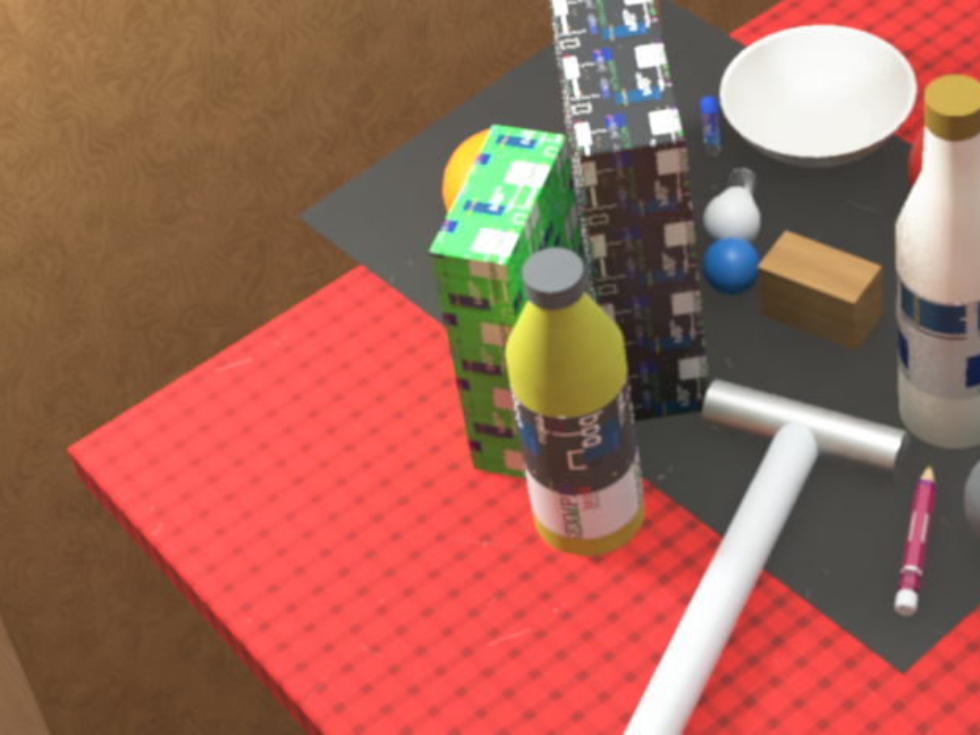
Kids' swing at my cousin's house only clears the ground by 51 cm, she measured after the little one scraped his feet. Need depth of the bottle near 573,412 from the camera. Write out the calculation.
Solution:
Physical size ≈ 5.8 cm
Edges: (514, 409), (629, 394)
Size in the image = √((629 - 514)² + (409 - 394)²) = 116 px
Focal length ≈ 2540 px
Depth = focal length × physical size / size in the image = 2540 × 5.8 / 116 = 127.0 cm
